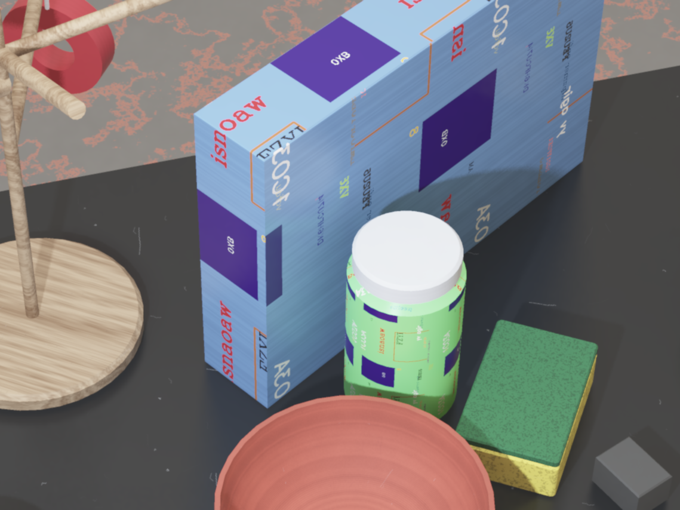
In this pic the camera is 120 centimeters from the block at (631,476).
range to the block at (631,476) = 120 centimeters
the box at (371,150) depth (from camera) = 119.3 centimeters
